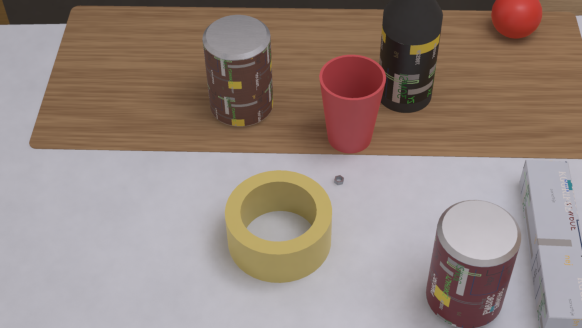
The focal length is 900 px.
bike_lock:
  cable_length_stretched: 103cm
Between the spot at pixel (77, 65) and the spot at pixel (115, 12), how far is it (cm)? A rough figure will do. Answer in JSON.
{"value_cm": 11}
